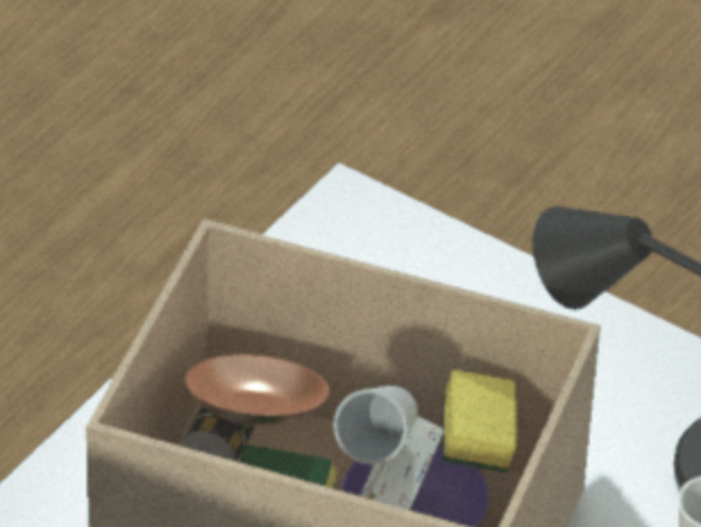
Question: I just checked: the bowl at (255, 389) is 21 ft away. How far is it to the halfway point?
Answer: 10.5 ft

